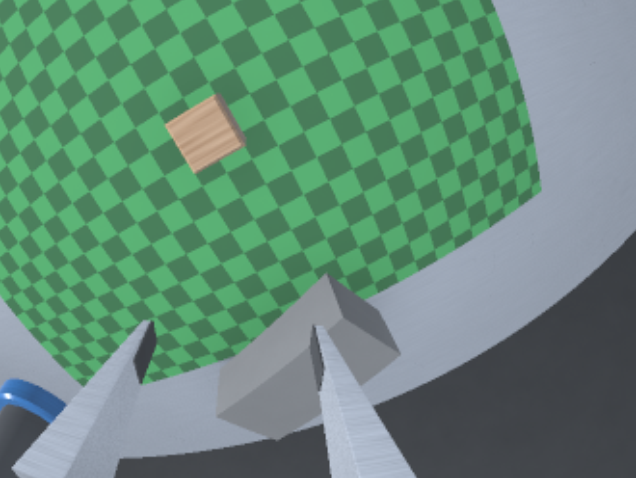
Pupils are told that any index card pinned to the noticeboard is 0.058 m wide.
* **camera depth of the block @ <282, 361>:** 0.155 m.
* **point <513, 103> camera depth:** 0.156 m.
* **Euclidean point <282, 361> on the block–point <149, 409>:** 0.142 m.
